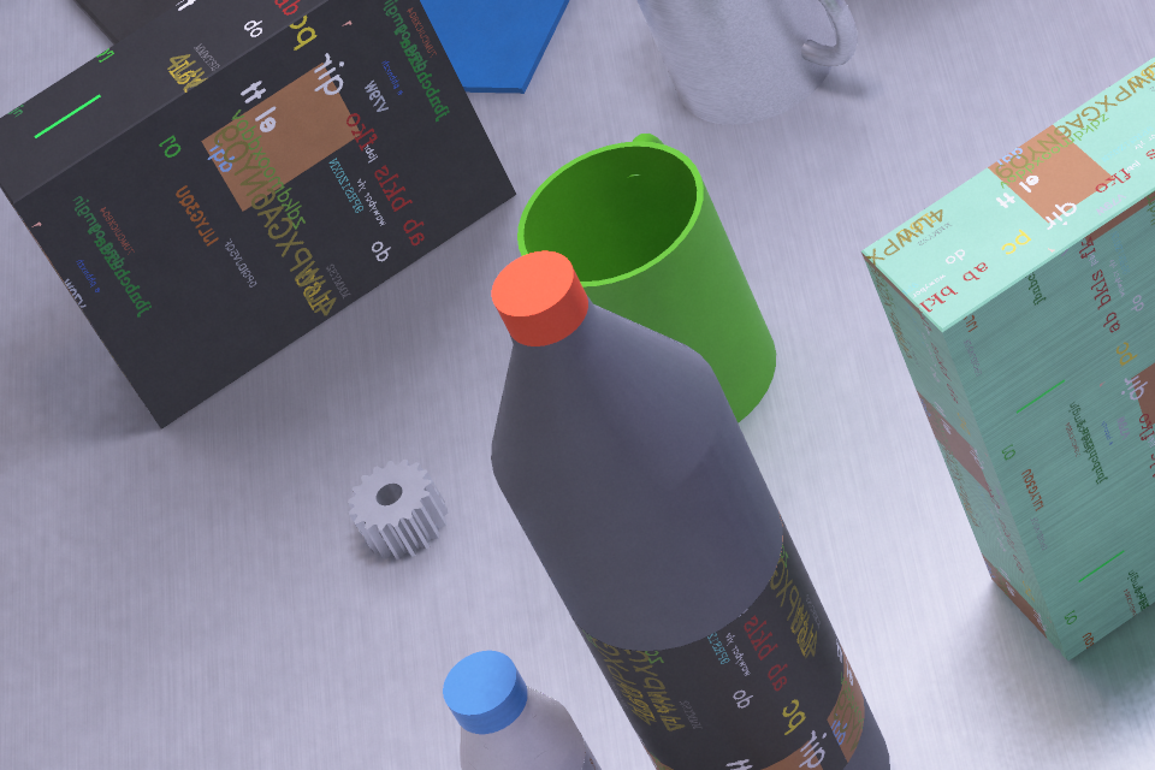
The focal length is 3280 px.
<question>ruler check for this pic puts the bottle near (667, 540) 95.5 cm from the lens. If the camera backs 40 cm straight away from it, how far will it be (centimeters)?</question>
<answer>135.5 cm</answer>
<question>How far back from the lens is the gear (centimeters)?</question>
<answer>121.8 cm</answer>
